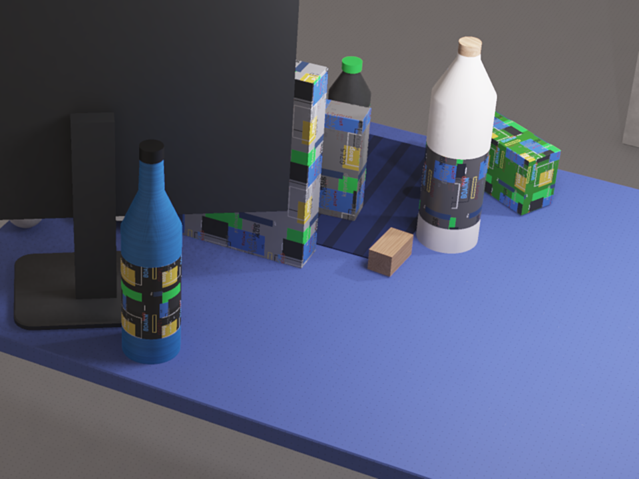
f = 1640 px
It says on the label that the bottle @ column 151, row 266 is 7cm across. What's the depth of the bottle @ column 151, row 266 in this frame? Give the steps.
Physical size = 7.0 cm (given)
Endpoints: (120, 251), (181, 251)
Apparent size = 181 - 120 = 61 px
Depth = focal length * physical size / apparent size = 1640 * 7.0 / 61 = 188.2 cm
